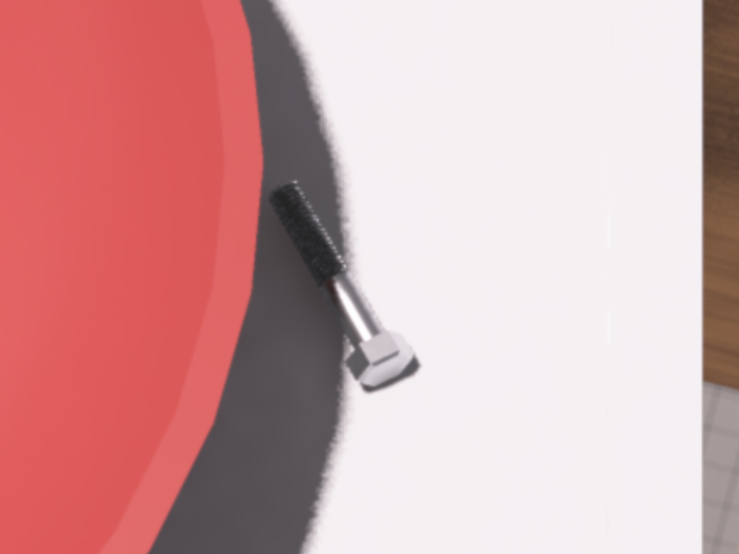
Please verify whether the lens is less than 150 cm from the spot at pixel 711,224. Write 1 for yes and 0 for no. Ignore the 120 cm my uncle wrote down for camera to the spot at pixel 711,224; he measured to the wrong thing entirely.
0
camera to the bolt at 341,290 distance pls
38 cm
